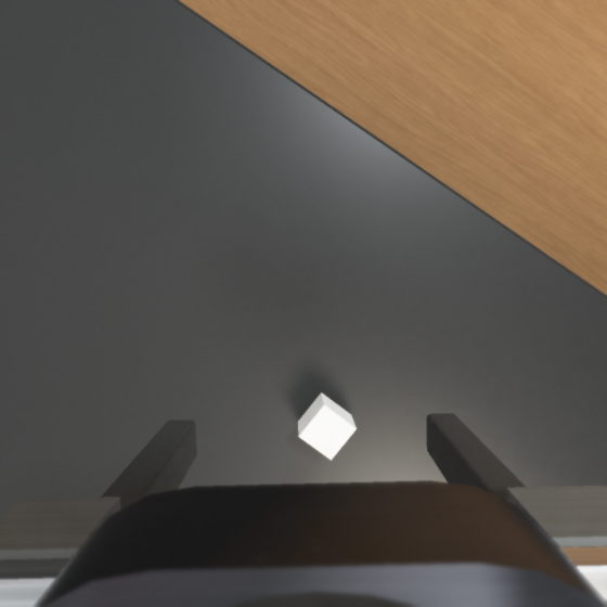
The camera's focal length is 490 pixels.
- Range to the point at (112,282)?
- 0.274 m.
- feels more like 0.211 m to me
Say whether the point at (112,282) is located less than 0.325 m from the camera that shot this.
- Yes.
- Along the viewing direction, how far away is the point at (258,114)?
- 0.266 m.
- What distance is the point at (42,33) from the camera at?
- 0.257 m.
